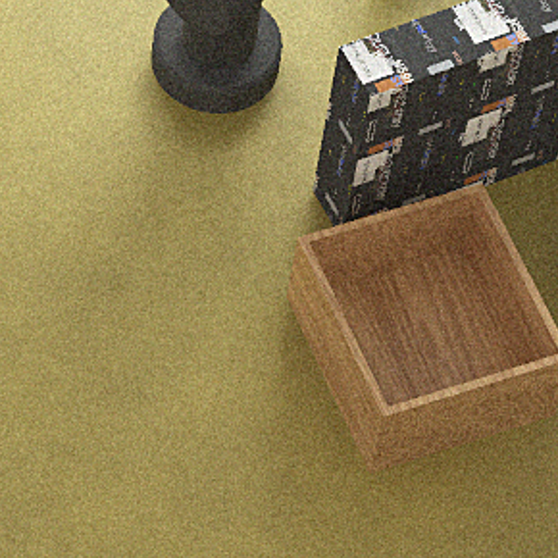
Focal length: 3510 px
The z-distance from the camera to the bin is 2.77 metres.
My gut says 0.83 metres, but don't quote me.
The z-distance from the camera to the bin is 2.77 metres.
